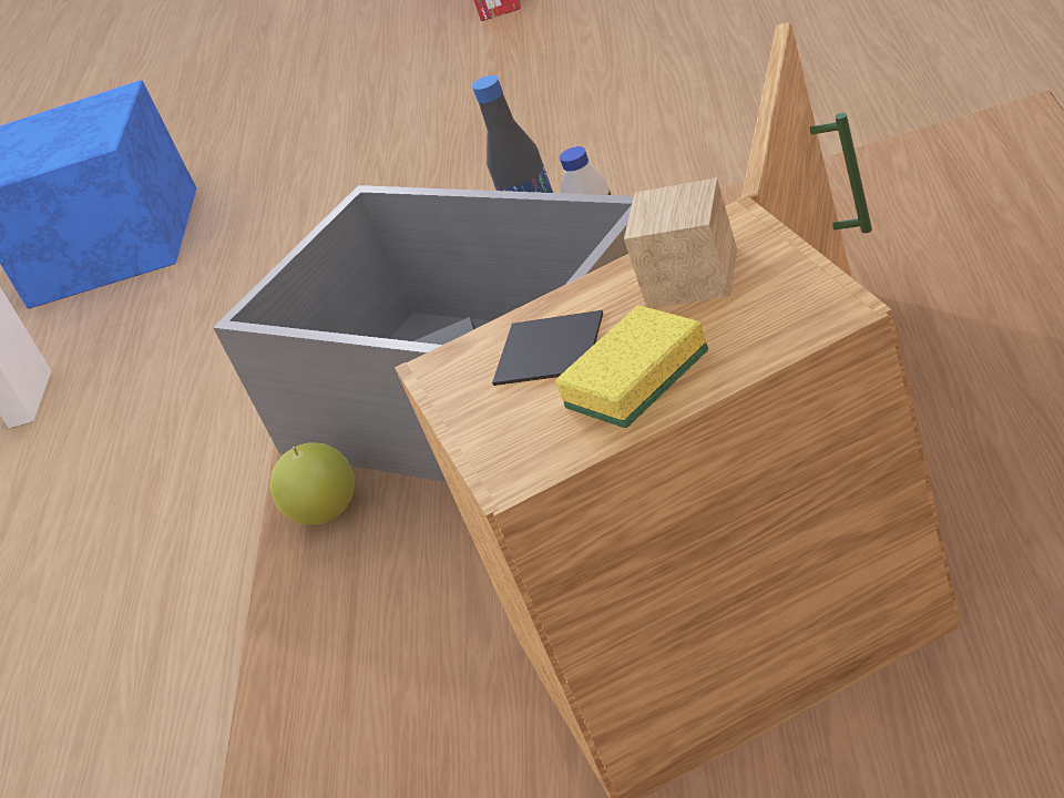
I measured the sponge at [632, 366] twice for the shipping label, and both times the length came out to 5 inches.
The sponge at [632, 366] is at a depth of 56 inches.
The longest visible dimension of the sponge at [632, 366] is 5 inches.
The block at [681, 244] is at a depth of 58 inches.
